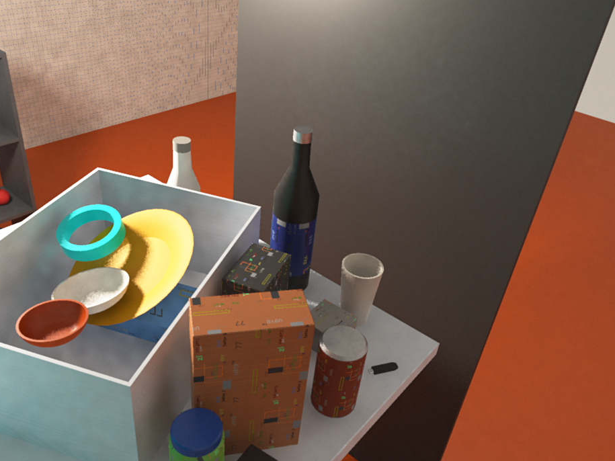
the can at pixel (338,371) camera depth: 73 cm
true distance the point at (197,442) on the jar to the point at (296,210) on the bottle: 40.9 cm
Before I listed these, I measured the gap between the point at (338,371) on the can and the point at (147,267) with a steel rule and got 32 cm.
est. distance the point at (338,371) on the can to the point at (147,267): 32 cm
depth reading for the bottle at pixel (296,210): 90.1 cm
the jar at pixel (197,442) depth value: 60.6 cm
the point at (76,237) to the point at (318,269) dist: 69.4 cm
